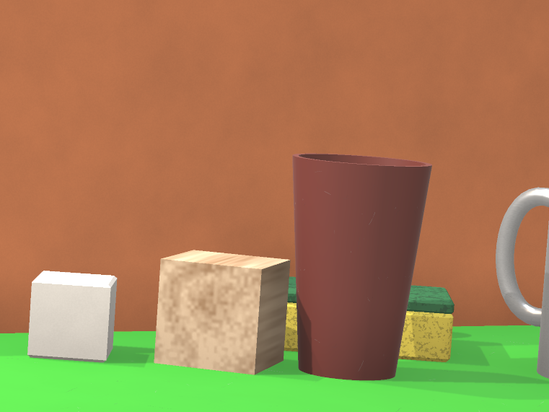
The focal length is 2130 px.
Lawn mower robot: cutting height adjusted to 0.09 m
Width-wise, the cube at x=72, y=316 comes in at 0.04 m.
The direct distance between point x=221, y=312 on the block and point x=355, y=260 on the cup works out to 0.07 m.
